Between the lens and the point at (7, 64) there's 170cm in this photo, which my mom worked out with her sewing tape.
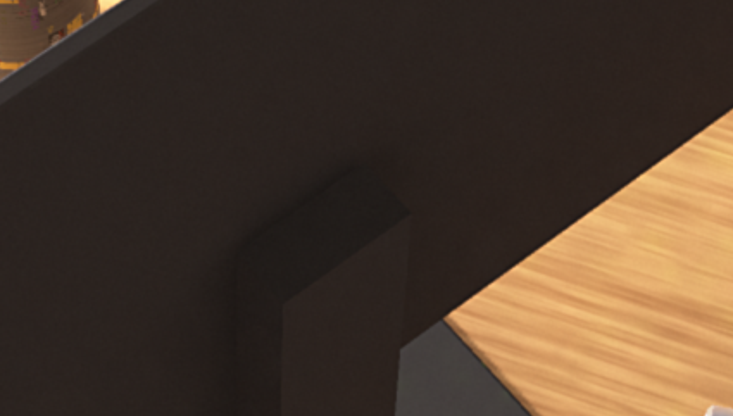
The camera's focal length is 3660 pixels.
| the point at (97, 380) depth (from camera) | 139cm |
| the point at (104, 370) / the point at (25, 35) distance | 33cm |
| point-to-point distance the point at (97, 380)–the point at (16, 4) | 32cm |
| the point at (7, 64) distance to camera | 170cm |
